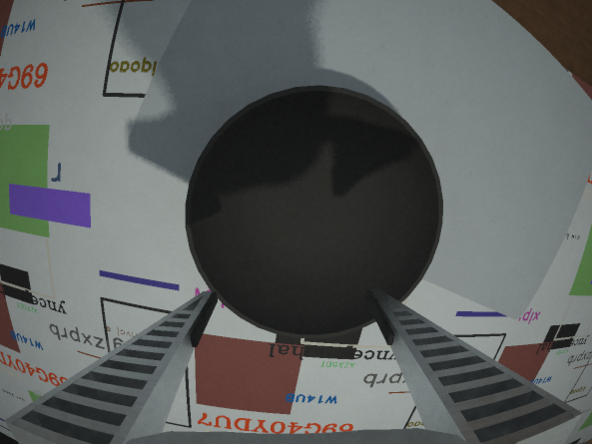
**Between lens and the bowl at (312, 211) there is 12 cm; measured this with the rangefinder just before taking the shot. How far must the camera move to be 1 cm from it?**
11 cm.

